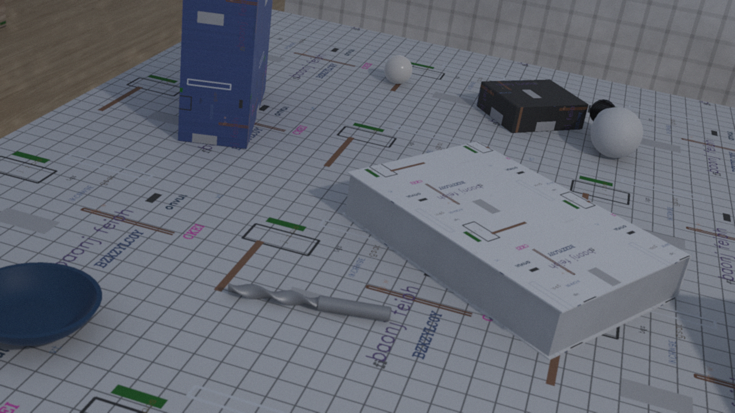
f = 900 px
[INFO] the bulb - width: 46 mm
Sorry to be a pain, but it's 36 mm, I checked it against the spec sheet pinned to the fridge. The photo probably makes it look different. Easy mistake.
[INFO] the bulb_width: 36 mm
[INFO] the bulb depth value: 641 mm
